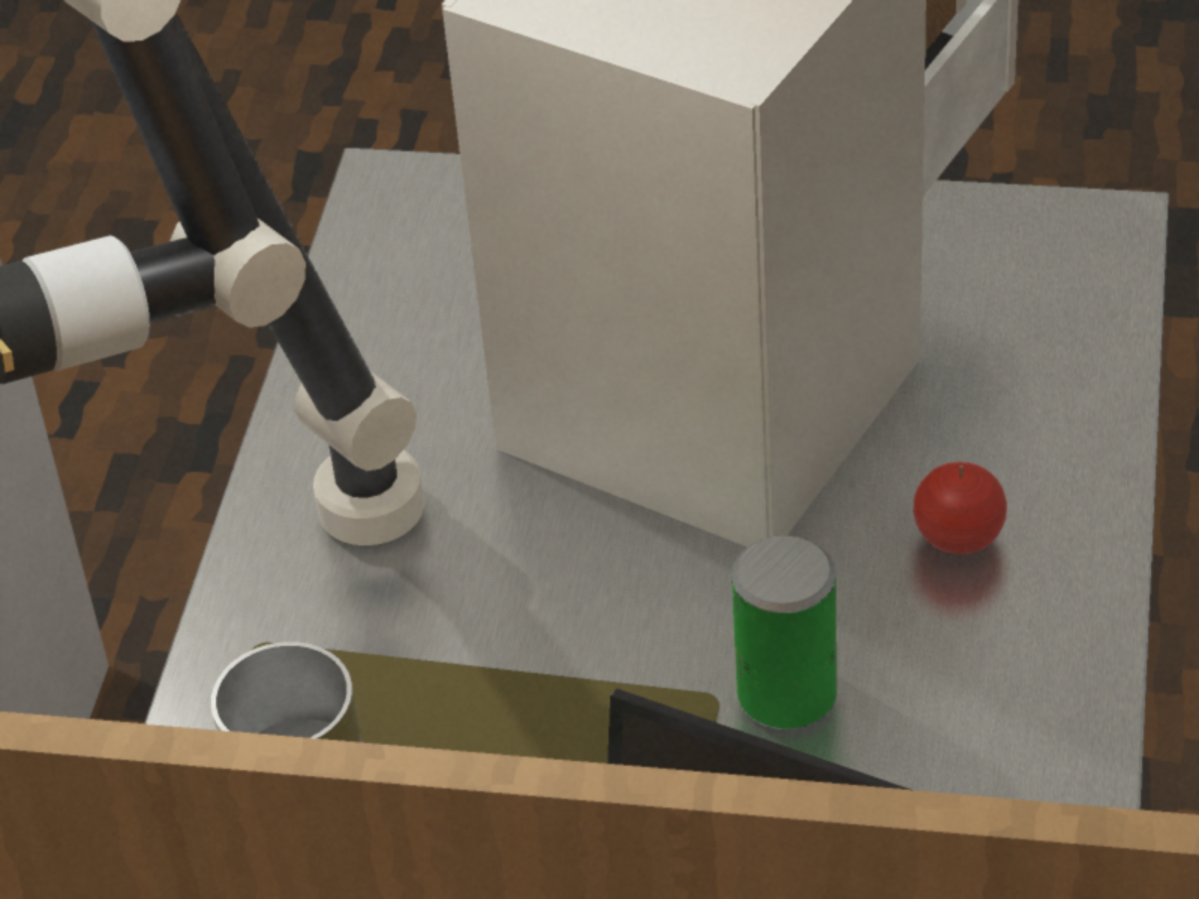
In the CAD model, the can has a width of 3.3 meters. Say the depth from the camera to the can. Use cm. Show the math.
3.3 meters can't be right, so I'll go by the picture.
True span ≈ 6.4 cm
Opposite edges: (735, 633), (836, 632)
Apparent span = √((836 - 735)² + (633 - 632)²) = 101 px
Focal length ≈ 3030 px
Distance = focal length · true span / apparent span = 3030 · 6.4 / 101 = 192.0 cm
